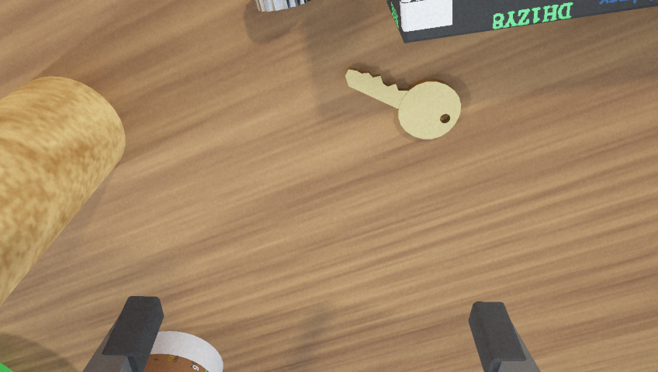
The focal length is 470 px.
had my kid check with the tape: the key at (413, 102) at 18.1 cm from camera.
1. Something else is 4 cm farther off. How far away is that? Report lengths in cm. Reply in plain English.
Going by the figure you gave, it's 22.1 cm.
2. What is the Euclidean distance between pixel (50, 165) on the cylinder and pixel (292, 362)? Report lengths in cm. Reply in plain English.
17.5 cm
